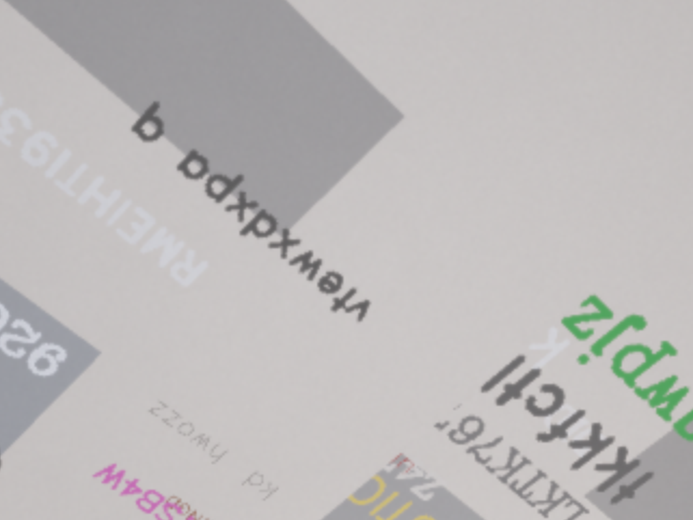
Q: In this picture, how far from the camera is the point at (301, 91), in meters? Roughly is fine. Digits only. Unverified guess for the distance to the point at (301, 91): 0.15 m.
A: 0.14
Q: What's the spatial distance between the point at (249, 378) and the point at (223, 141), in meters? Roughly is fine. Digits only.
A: 0.04
